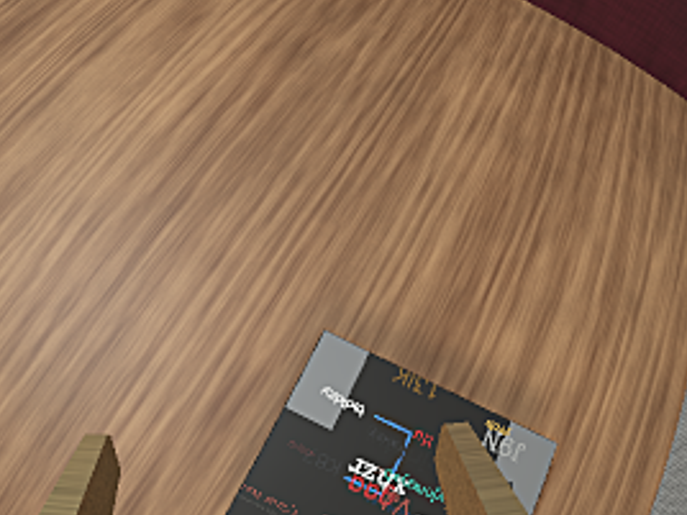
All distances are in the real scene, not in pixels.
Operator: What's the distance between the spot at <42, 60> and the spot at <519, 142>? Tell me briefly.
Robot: 438 mm
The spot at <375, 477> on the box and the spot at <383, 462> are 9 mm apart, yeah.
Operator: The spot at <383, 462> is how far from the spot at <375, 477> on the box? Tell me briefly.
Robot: According to the information above, 9 mm.
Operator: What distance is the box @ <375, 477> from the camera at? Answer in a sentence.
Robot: That's 260 mm.
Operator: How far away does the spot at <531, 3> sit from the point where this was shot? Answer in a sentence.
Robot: That's 503 mm.
